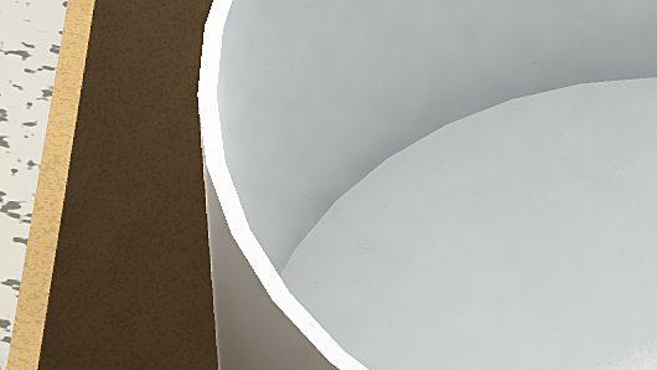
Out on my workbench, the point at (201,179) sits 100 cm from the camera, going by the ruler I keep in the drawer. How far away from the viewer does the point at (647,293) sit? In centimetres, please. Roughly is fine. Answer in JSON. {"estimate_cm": 87}
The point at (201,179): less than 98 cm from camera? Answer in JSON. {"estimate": false}
